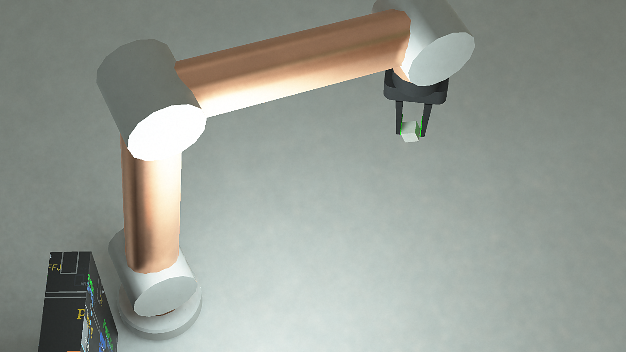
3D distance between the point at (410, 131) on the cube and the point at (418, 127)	0.02 m
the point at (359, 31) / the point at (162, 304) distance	0.55 m
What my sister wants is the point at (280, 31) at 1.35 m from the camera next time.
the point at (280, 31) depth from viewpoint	2.19 m
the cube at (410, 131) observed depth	1.78 m
